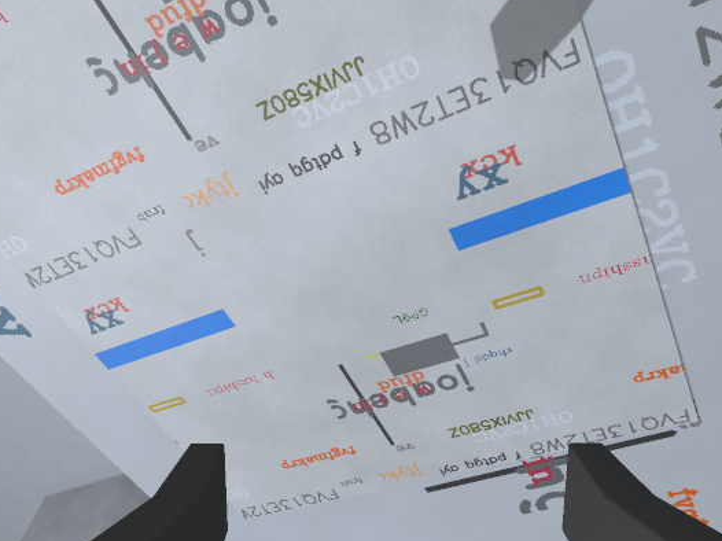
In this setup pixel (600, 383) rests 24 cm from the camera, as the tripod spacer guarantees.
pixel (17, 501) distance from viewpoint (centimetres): 199.2
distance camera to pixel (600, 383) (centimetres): 24
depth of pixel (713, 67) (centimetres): 17.1
